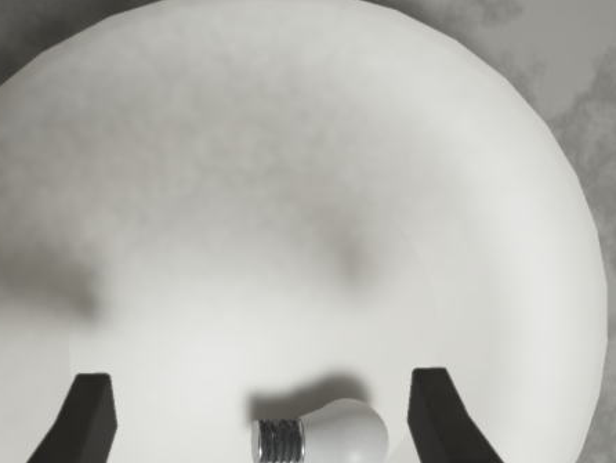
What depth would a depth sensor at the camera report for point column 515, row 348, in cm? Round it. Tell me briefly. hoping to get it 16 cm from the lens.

Somewhere near 17 cm.

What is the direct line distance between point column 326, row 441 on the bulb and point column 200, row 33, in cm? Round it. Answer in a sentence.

The distance is about 10 cm.

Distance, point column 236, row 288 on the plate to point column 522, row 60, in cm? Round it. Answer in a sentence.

They're about 10 cm apart.

